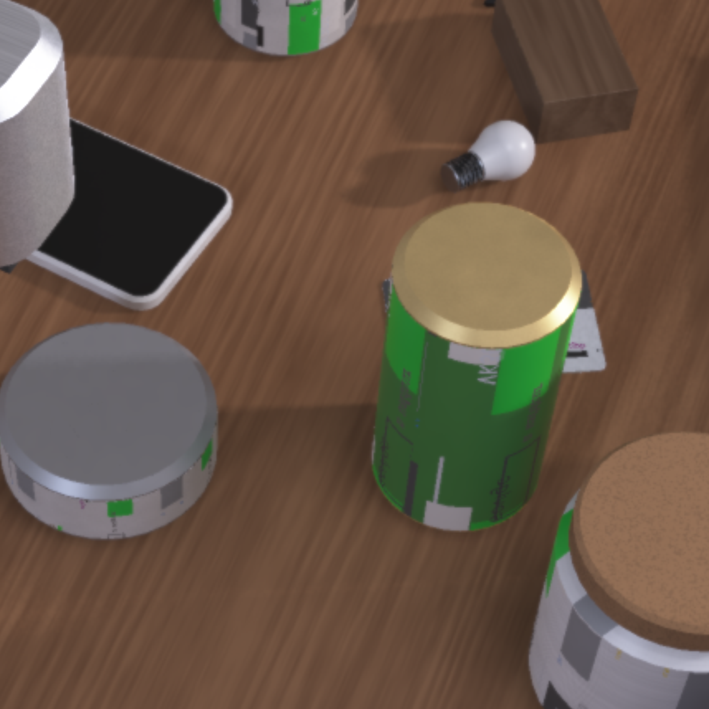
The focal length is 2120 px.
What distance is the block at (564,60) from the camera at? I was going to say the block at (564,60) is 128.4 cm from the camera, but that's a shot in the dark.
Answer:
about 94.8 cm
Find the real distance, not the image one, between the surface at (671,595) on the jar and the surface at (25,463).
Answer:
about 24.9 cm
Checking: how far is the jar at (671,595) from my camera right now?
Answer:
about 69.3 cm
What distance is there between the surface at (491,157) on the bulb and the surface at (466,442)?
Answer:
about 18.7 cm
